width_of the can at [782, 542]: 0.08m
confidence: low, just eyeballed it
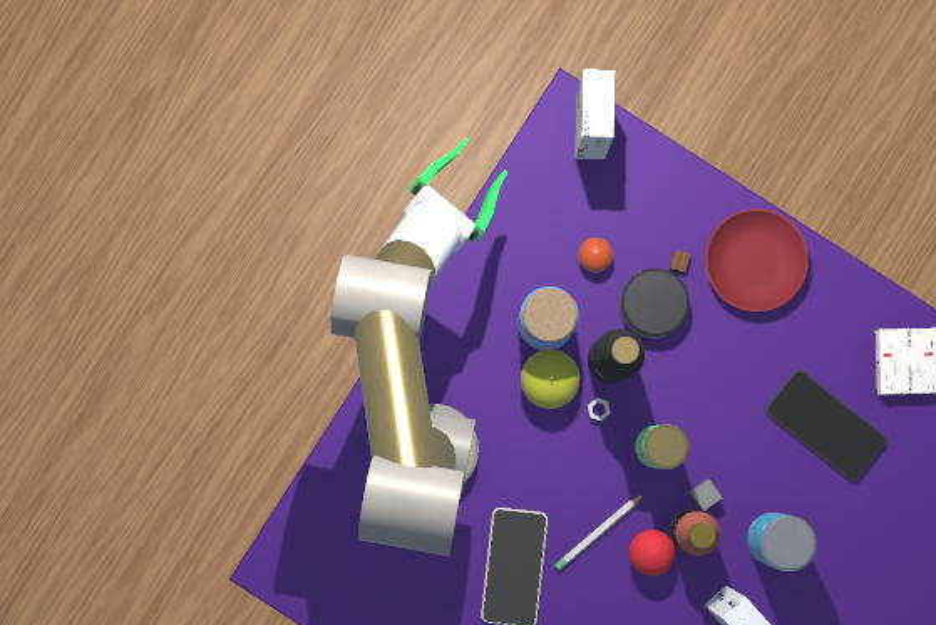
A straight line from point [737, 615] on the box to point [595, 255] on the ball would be 0.48m long.
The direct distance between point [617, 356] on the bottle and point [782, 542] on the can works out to 0.31m.
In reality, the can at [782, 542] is 0.06m wide.
